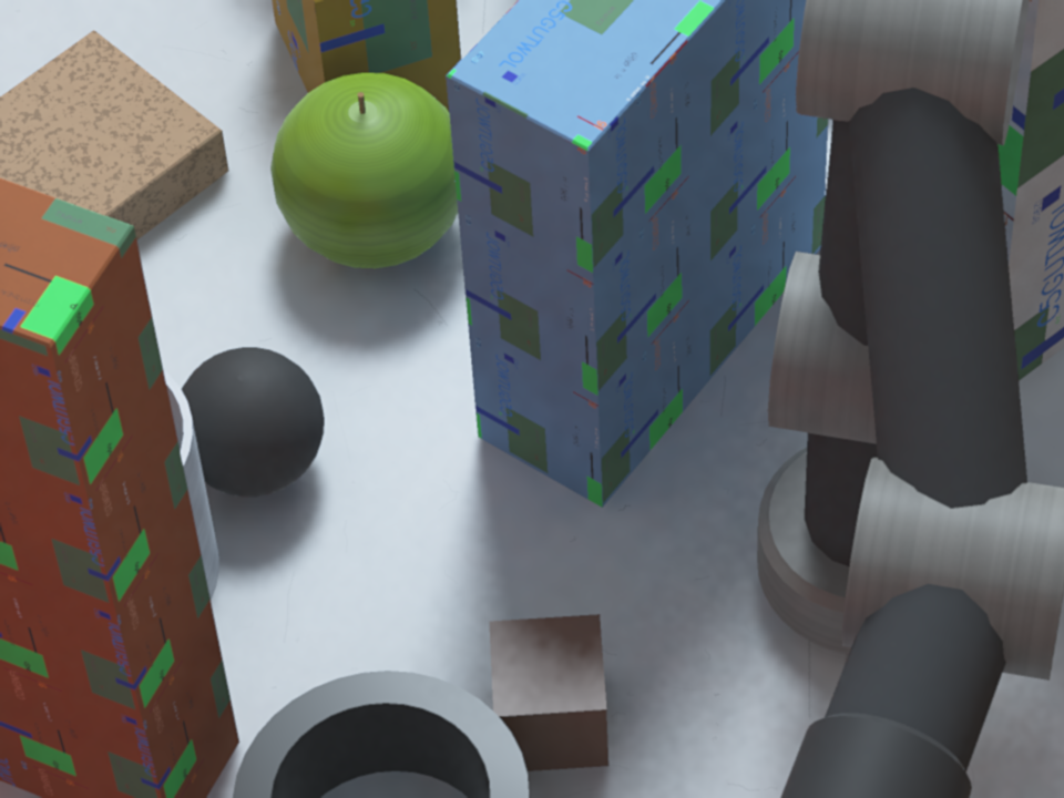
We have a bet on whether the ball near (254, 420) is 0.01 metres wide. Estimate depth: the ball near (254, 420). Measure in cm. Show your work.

Actual span ≈ 4.9 cm
Endpoints: (195, 435), (321, 403)
Apparent span = √((321 − 195)² + (435 − 403)²) = 130 px
Focal length ≈ 3580 px
Depth = focal length × actual span / apparent span = 3580 × 4.9 / 130 = 134.9 cm
